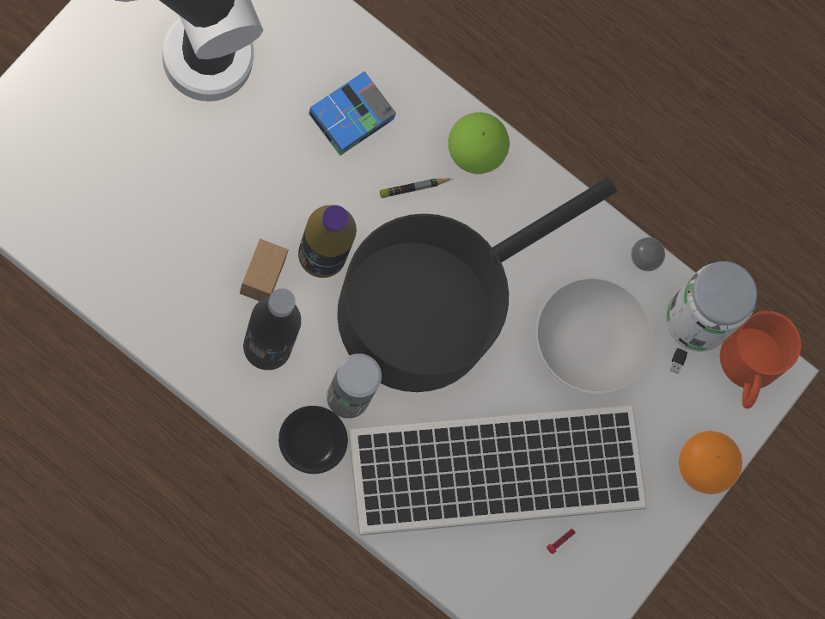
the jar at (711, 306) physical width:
0.08 metres.
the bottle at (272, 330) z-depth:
2.83 metres.
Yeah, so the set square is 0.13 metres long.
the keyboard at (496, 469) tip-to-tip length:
0.36 metres.
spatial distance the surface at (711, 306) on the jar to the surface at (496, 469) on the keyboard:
0.33 metres.
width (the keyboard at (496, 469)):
0.13 metres.
